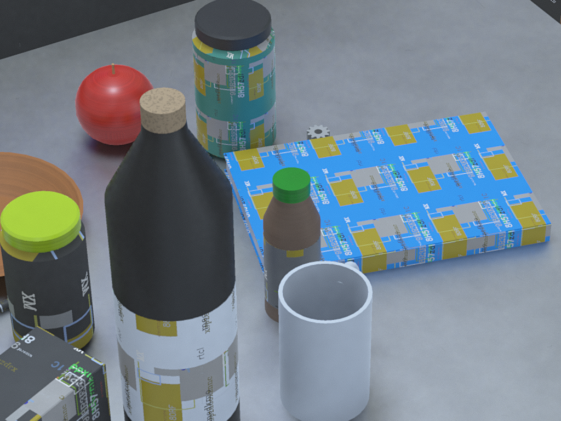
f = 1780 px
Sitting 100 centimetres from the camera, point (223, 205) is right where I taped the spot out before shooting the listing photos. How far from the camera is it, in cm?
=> 100 centimetres.
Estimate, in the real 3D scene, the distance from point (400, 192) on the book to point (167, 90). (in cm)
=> 35.5 centimetres.
